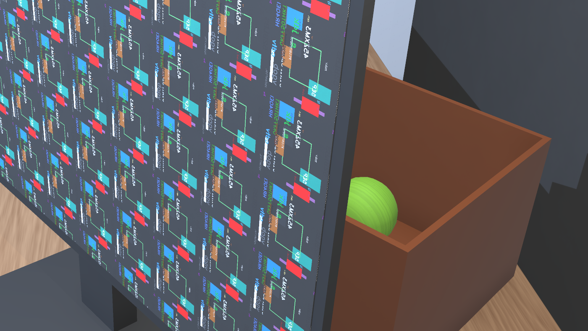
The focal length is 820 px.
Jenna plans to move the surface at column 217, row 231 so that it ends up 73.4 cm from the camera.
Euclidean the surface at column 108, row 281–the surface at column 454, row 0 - 117.1 cm
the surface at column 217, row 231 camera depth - 54.5 cm
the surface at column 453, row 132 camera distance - 85.9 cm
